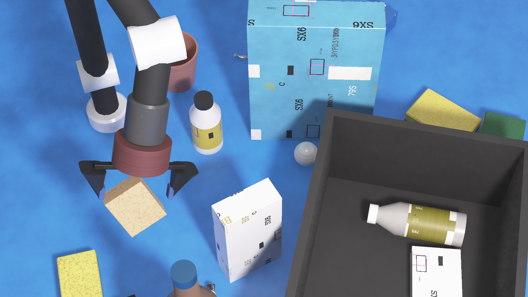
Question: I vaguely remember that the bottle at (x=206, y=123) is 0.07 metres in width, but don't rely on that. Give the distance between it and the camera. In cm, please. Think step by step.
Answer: Physical size ~ 4.9 cm
Endpoints: (190, 124), (221, 120)
Size in pixels = sqrt((221 - 190)**2 + (124 - 120)**2) = 31 px
Focal length ~ 880 px
Distance from the camera = focal length * physical size / size in pixels = 880 * 4.9 / 31 = 139.1 cm
